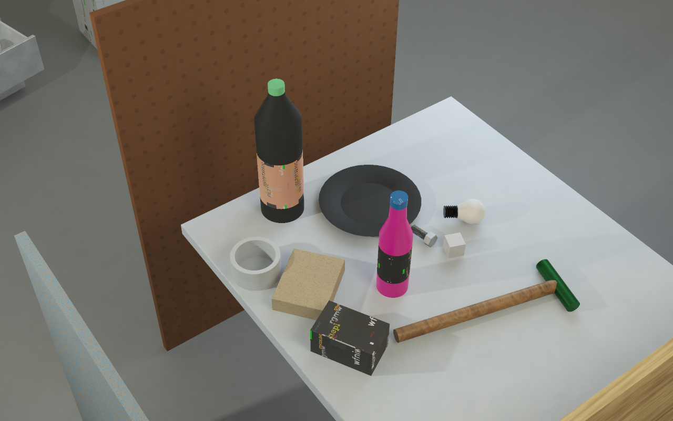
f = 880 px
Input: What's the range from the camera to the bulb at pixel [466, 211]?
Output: 1.72m.
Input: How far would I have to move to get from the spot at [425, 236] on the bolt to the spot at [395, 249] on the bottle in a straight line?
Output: 0.19m.
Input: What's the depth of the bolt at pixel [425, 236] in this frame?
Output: 1.71m.
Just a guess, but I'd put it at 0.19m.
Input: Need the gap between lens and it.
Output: 1.71m.
